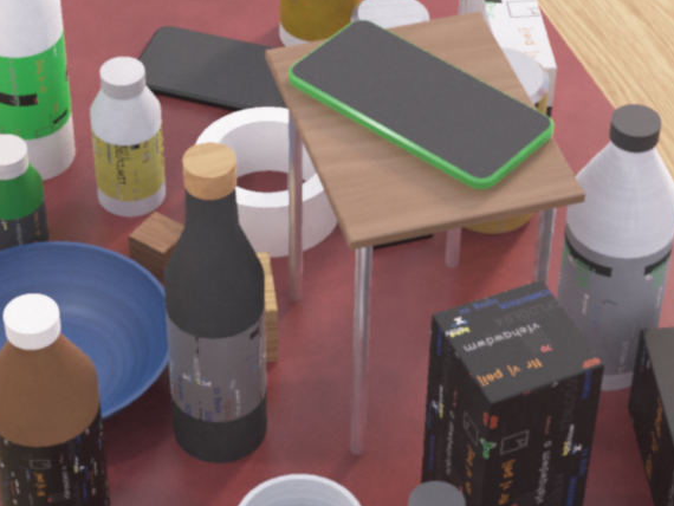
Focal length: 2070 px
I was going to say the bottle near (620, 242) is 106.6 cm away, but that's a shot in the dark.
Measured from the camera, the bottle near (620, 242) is 126.3 cm away.
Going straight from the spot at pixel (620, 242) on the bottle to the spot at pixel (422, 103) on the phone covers 15 cm.
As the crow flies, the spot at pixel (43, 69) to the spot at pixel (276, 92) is 20.2 cm.
